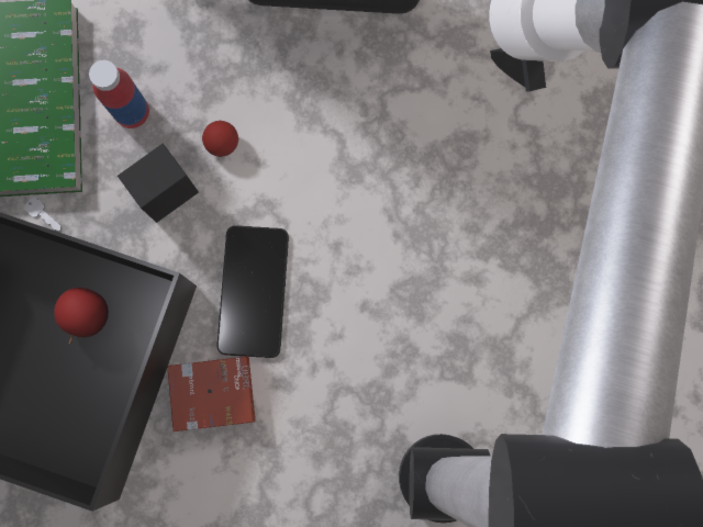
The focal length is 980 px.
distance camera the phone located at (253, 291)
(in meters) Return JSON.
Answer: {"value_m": 1.144}
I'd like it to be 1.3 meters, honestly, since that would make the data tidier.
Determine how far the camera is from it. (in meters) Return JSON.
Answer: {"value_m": 1.144}
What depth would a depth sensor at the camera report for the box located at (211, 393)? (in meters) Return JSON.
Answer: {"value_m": 1.106}
